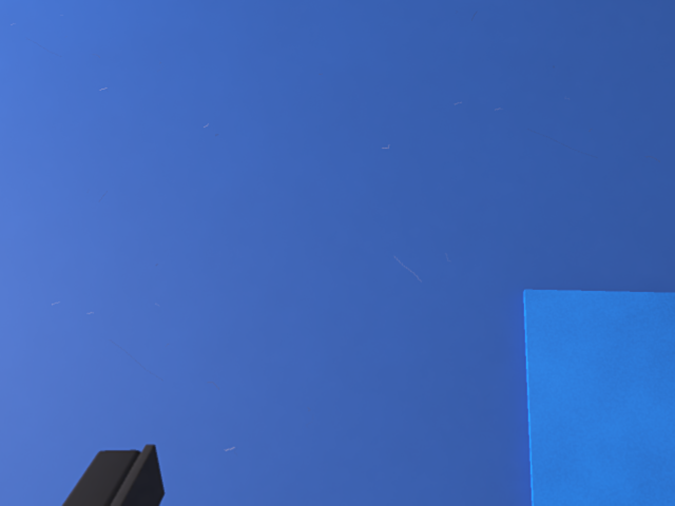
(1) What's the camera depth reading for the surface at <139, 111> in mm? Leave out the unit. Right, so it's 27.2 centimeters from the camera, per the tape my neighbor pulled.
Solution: 272
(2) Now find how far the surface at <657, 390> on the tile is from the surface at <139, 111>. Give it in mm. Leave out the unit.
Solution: 248
